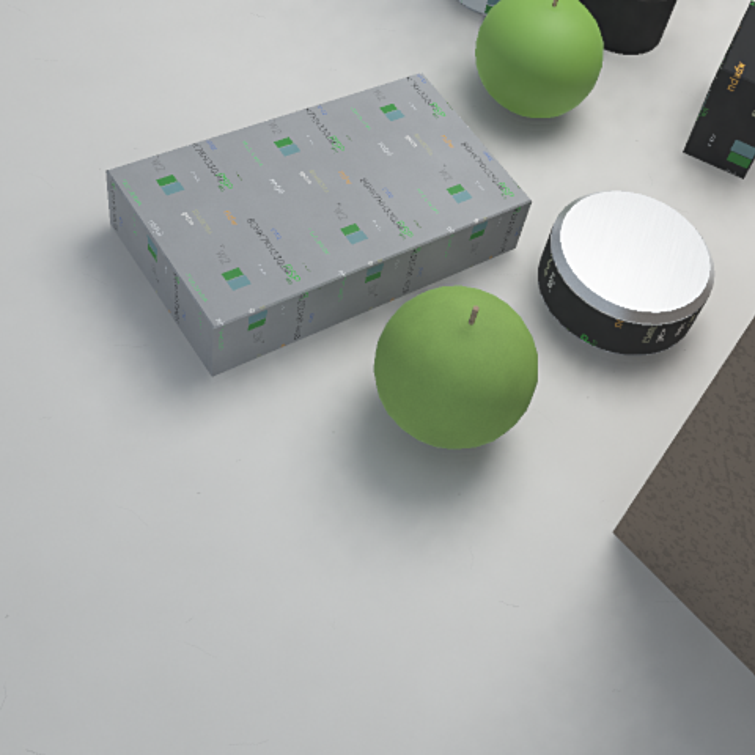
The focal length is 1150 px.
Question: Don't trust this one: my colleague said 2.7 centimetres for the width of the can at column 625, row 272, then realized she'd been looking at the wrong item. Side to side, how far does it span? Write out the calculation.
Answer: Distance from the camera ≈ 55.6 cm
Opposite edges: (549, 235), (700, 311)
Apparent size = √((700 - 549)² + (311 - 235)²) = 169 px
Actual size = distance from the camera · apparent size / focal length = 55.6 · 169 / 1150 = 8.2 cm
